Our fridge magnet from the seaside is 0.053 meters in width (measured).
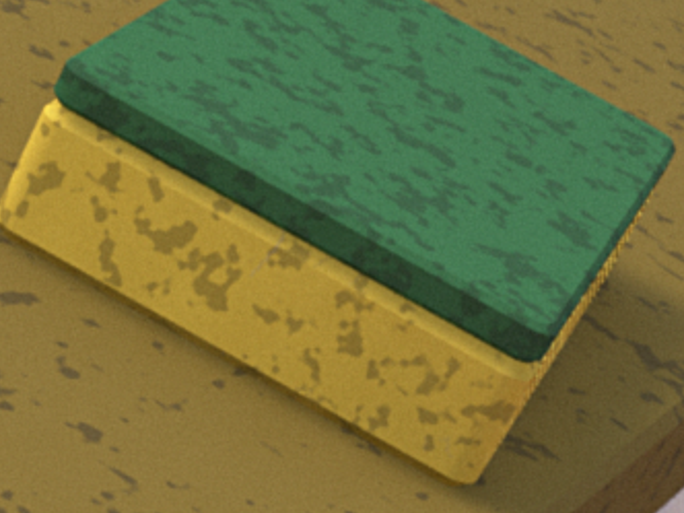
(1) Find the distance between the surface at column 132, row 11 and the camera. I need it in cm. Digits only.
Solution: 51.1
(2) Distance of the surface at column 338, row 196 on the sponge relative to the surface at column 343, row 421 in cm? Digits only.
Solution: 2.9
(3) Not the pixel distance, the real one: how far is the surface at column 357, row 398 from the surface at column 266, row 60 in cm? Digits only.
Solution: 5.8
